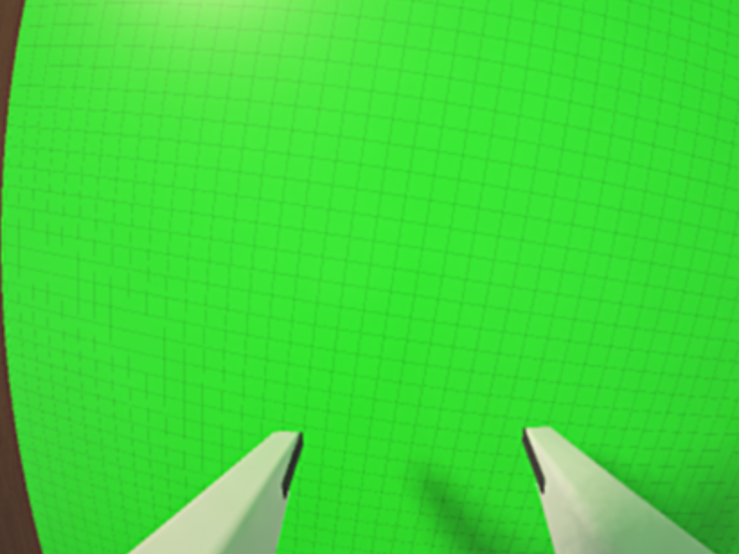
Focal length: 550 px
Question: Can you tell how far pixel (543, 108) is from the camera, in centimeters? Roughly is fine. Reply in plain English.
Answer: The z-distance from the camera to pixel (543, 108) is 19 centimetres.

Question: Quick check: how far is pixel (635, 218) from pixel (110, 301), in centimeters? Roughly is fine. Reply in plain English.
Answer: The Euclidean distance from pixel (635, 218) to pixel (110, 301) measures 22 centimetres.

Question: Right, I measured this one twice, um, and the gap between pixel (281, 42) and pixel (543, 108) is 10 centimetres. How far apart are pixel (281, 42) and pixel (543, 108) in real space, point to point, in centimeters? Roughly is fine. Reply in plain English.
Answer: The vector from pixel (281, 42) to pixel (543, 108) has a length of 10 centimetres.

